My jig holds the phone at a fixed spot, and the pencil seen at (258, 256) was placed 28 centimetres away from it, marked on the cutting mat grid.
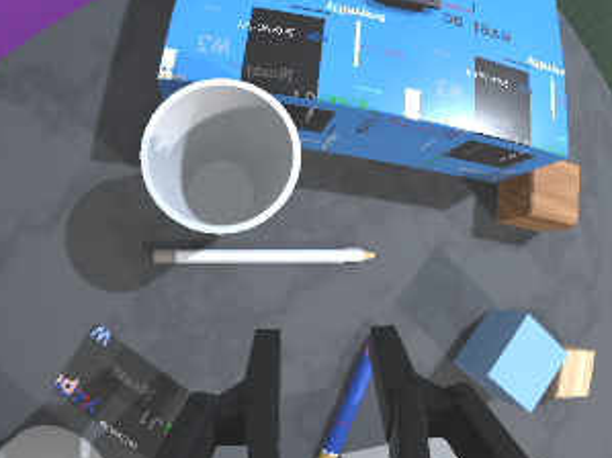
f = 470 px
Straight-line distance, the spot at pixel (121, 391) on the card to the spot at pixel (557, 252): 32 centimetres.
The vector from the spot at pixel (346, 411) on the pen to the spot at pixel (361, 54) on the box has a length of 21 centimetres.
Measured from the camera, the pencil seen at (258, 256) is 28 centimetres away.
